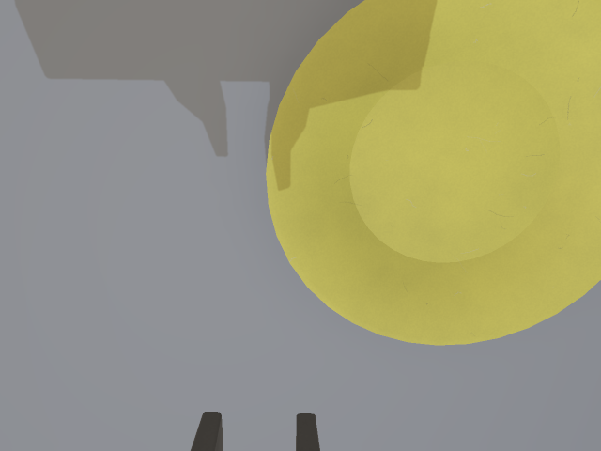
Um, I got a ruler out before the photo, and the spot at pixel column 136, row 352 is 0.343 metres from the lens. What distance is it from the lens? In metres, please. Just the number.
0.343
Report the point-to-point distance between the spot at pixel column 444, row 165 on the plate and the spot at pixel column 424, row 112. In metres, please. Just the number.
0.032
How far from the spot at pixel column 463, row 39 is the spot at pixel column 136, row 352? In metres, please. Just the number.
0.264
